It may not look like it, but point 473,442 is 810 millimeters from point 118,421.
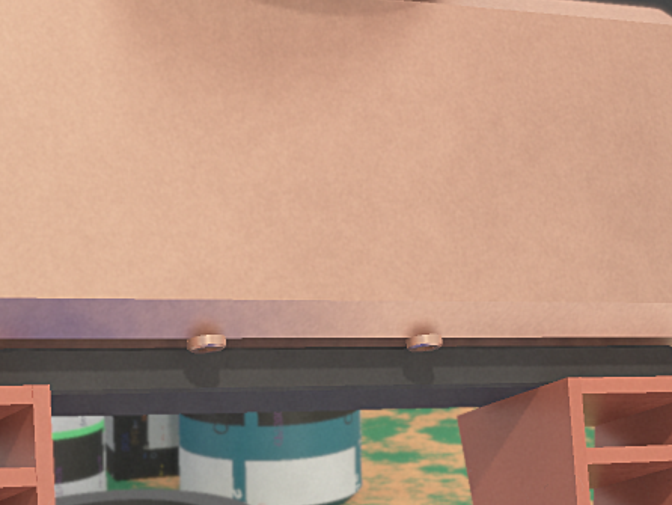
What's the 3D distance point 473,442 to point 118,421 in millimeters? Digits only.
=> 810
